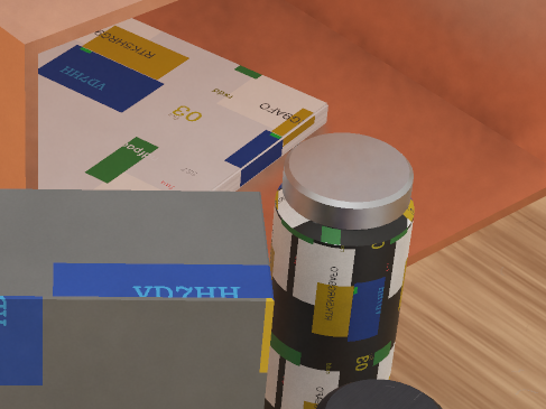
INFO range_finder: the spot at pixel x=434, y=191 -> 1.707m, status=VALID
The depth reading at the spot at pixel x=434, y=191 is 1.707m.
